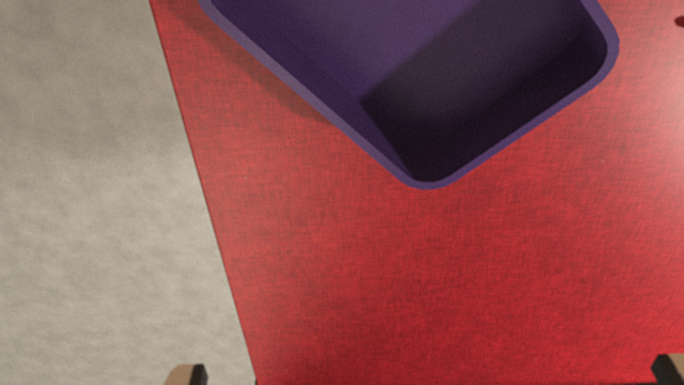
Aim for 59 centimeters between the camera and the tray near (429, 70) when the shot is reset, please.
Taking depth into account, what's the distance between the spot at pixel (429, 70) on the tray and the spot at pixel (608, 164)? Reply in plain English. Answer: About 18.5 centimeters.
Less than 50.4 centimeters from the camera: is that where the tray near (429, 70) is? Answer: yes
